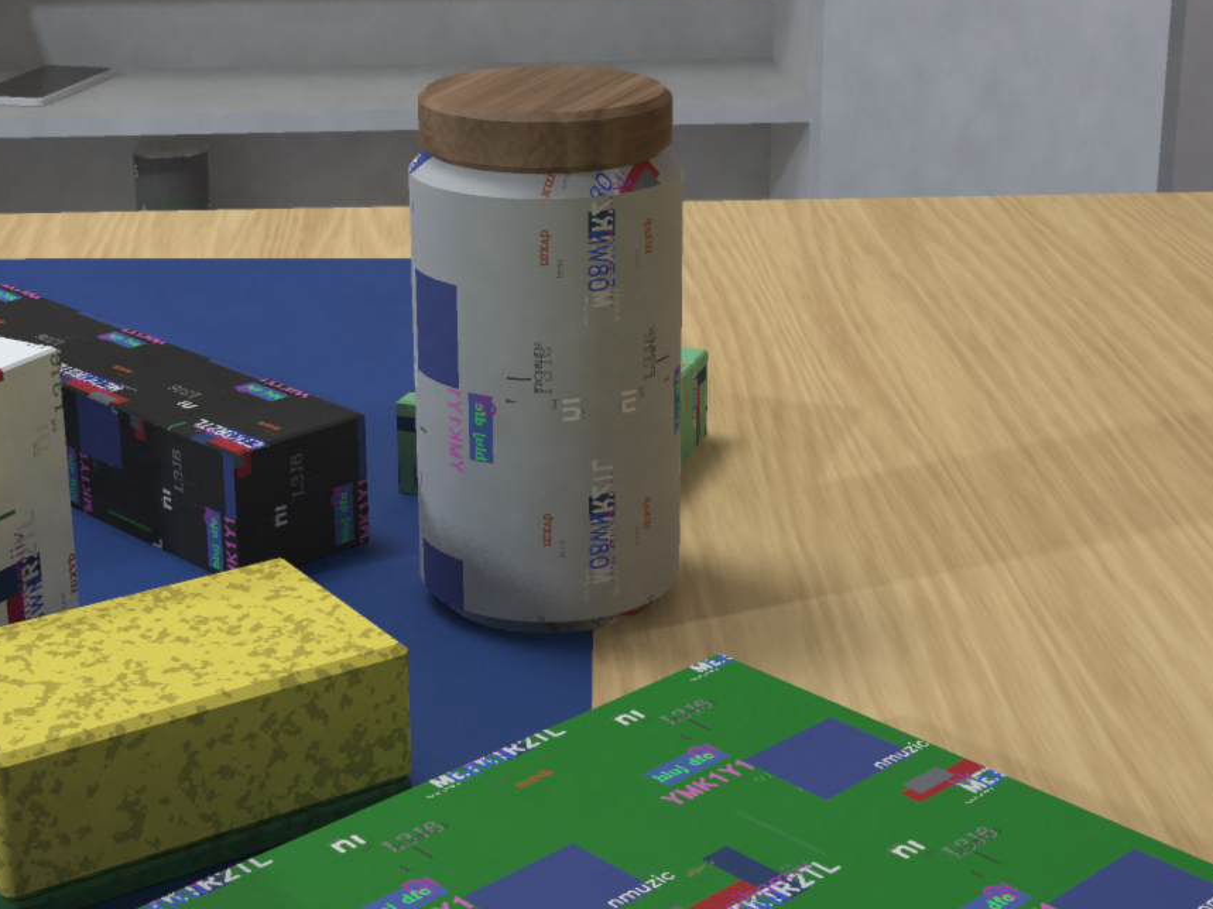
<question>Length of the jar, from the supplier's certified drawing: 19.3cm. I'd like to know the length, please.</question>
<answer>19.3cm.</answer>
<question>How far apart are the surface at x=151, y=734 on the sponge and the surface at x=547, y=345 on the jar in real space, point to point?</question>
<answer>19.5cm.</answer>
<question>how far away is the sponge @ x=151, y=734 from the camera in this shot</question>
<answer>60.2cm.</answer>
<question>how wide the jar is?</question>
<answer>9cm.</answer>
